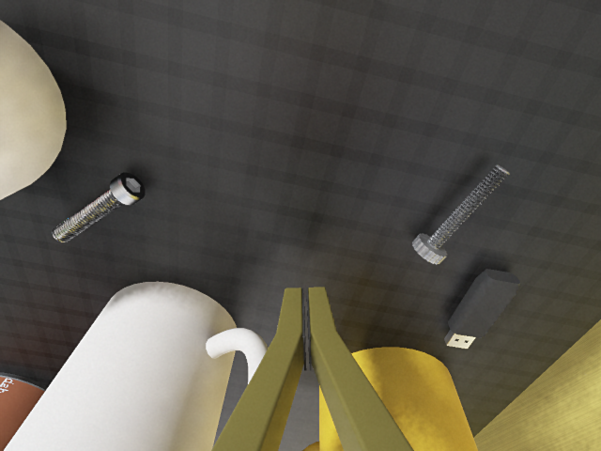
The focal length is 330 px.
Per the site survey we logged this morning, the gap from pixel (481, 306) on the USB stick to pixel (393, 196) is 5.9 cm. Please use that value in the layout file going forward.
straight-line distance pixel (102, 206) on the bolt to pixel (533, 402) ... 43.8 cm.
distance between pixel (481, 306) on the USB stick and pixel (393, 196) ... 5.9 cm.
